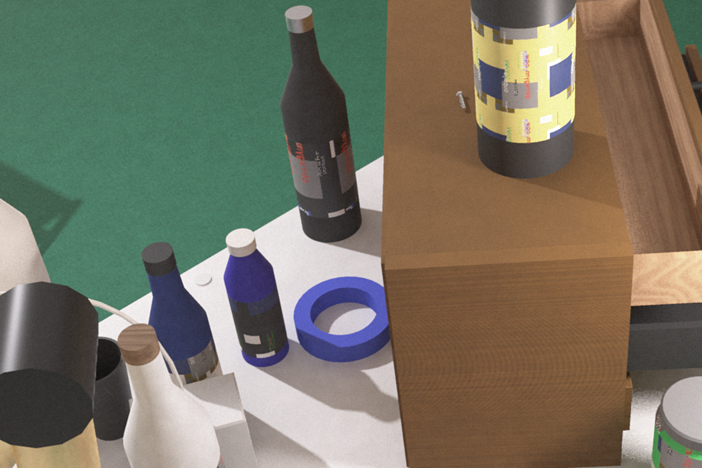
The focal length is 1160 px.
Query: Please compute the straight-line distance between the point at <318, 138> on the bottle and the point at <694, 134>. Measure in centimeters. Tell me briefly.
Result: It comes to 42.9 centimetres.
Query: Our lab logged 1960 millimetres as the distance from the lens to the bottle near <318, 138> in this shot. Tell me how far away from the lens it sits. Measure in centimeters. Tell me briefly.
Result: It's 196 centimetres away.
